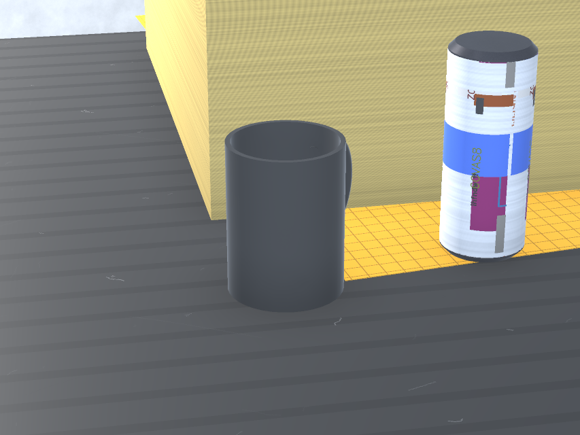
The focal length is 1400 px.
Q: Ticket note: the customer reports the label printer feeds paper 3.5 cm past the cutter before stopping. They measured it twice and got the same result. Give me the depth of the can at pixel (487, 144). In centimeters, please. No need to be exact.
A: 82 cm
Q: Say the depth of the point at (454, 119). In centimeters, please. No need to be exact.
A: 83 cm
